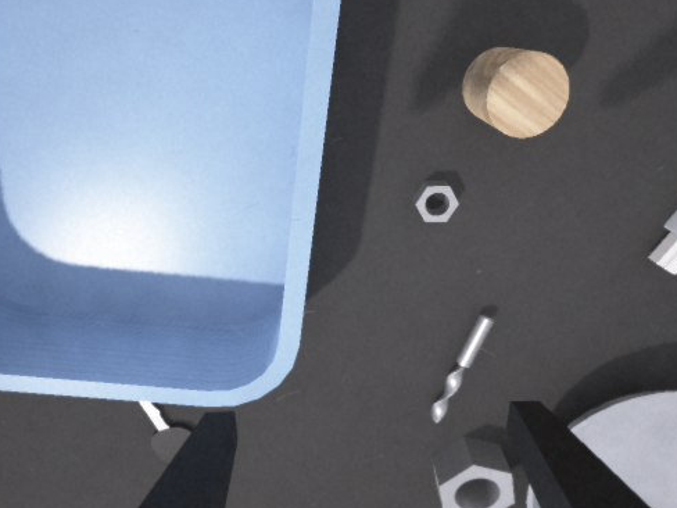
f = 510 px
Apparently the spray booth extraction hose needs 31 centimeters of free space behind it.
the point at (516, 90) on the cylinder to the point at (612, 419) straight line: 19.8 centimeters
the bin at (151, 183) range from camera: 21.3 centimeters
